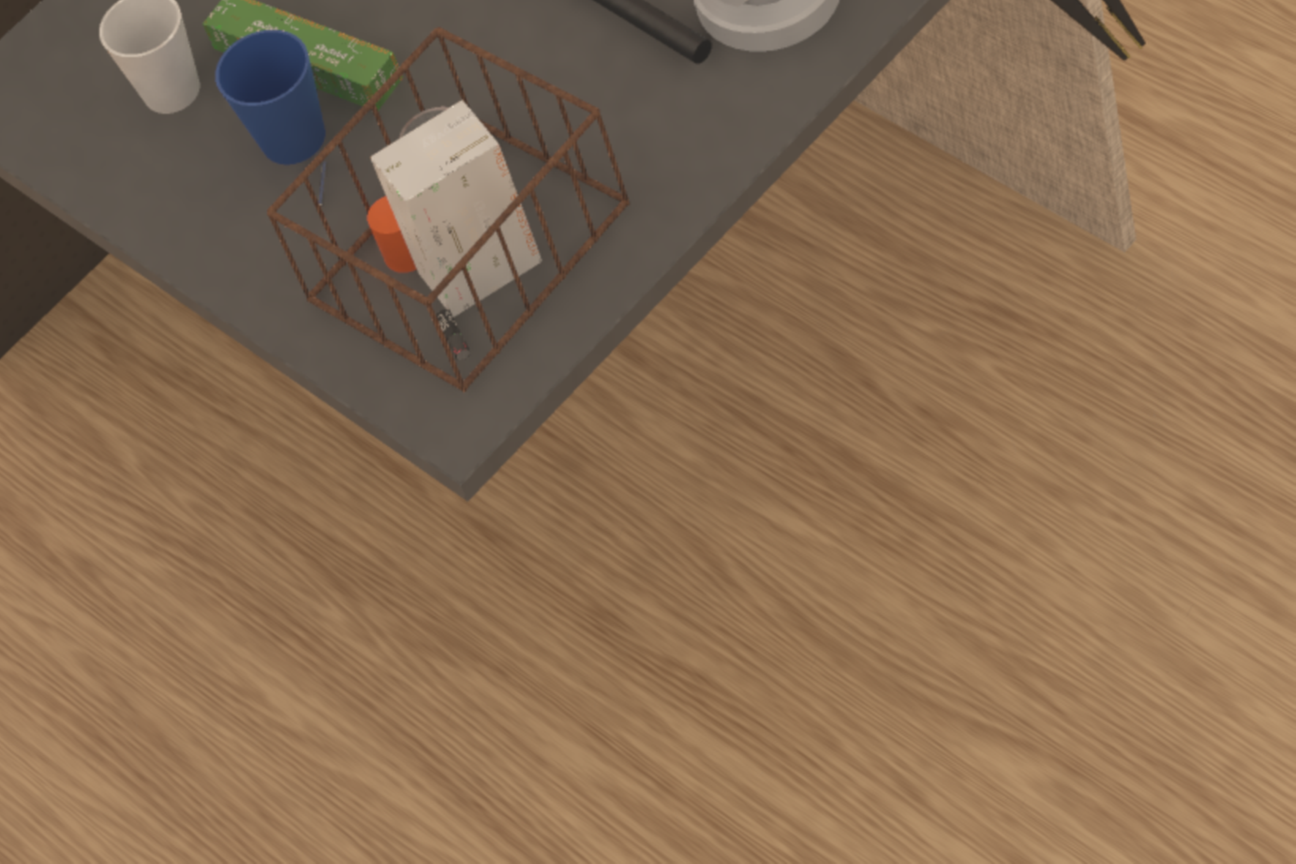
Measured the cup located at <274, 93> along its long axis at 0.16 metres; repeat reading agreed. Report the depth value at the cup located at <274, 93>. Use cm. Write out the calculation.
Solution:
Actual size ≈ 16.0 cm (given)
Edges: (254, 33), (283, 163)
Size in pixels = √((283 - 254)² + (163 - 33)²) = 133 px
Focal length ≈ 3600 px
Depth = focal length × actual size / size in pixels = 3600 × 16.0 / 133 = 433.1 cm
